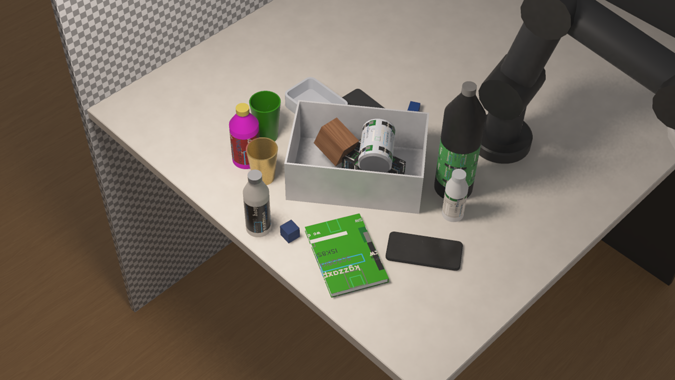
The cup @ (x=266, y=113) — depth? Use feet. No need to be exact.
That's 7 feet.
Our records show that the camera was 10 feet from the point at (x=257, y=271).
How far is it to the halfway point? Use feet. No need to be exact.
Going by the figure you gave, it's 5 feet.
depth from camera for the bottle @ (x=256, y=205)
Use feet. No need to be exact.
Depth: 6 feet.
